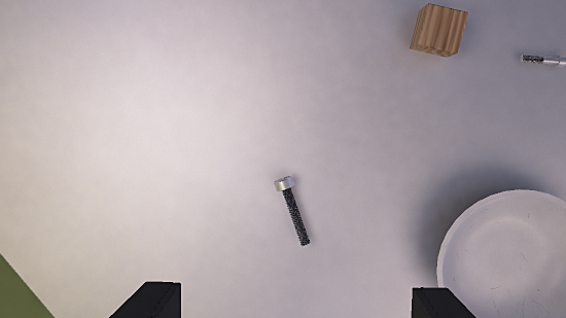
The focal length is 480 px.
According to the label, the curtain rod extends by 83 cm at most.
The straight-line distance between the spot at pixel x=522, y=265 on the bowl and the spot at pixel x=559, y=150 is 7 cm.
